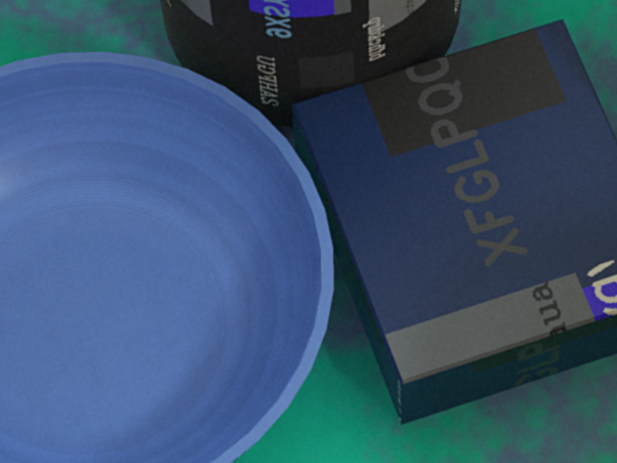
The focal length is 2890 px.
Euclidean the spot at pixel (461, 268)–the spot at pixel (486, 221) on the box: 15 mm
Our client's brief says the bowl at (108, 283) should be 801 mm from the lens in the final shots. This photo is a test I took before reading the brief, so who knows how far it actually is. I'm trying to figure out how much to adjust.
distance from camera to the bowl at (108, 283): 748 mm
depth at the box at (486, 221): 726 mm
